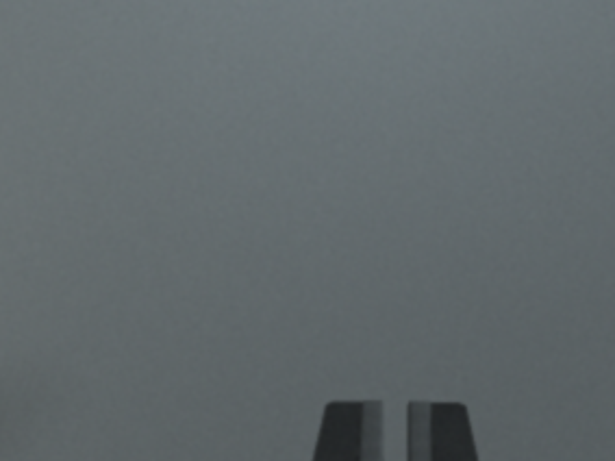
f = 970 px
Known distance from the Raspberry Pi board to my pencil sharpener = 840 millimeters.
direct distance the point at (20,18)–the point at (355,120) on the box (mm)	55
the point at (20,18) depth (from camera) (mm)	155
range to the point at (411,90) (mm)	158
